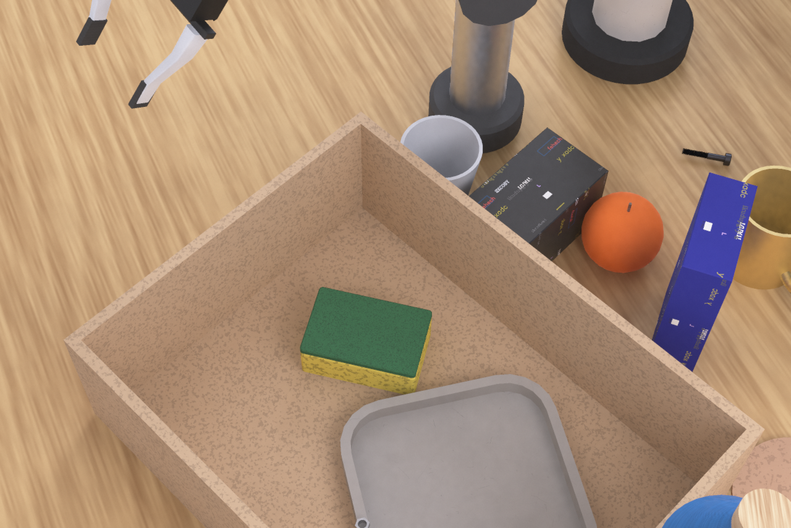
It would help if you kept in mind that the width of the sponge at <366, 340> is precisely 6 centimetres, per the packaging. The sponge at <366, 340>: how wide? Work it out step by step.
Physical span = 6.0 cm (your figure)
So the width is 6.0 cm.
